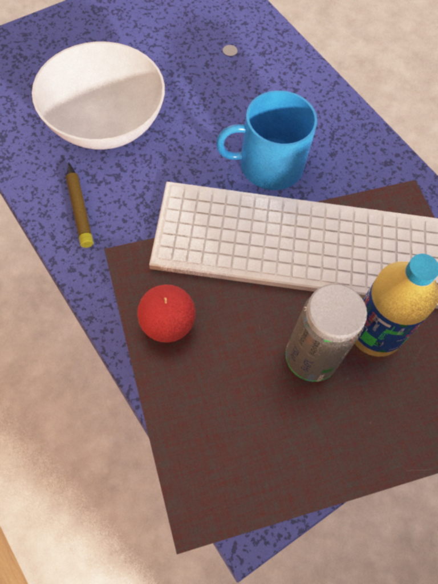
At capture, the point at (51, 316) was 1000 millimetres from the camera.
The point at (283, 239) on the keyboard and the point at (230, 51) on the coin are 255 millimetres apart.
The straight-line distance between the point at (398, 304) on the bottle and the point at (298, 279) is 117 millimetres.
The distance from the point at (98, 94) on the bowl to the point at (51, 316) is 468 millimetres.
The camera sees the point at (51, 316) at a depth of 1000 millimetres.
